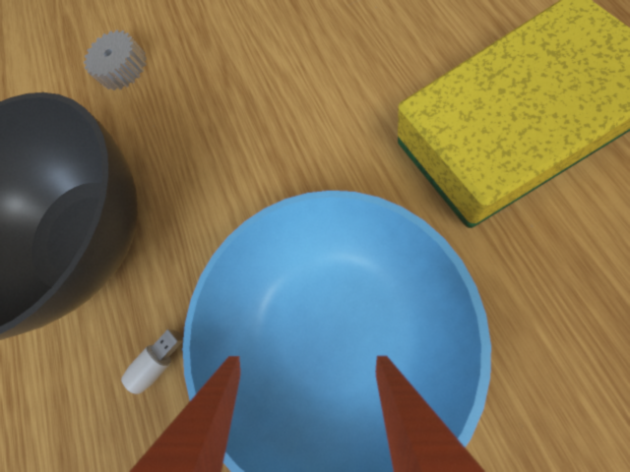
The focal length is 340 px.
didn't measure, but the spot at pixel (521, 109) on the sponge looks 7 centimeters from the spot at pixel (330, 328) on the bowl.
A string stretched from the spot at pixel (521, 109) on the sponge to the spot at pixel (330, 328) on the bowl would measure 12 centimeters.
